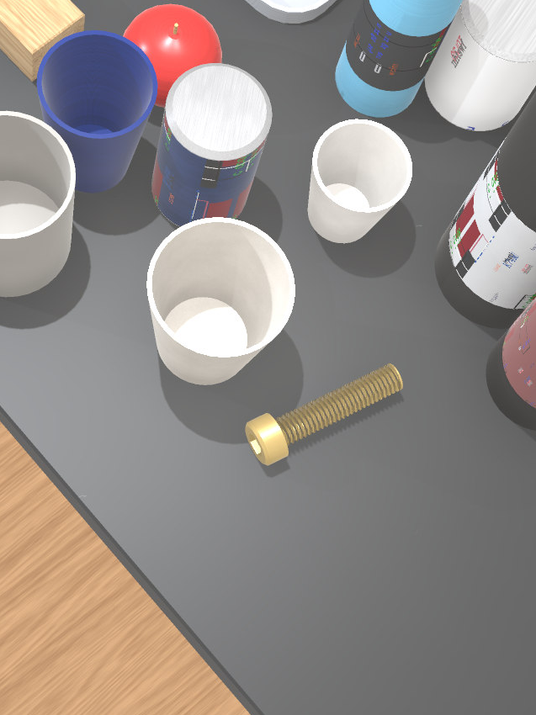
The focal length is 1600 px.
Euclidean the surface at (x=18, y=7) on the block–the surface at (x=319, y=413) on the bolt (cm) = 33.9
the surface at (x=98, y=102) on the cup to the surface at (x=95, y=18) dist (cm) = 8.7
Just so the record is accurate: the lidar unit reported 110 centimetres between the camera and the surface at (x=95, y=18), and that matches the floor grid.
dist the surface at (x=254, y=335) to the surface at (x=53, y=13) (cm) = 25.1
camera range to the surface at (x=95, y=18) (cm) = 110
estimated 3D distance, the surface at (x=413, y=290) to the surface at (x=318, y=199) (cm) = 9.9
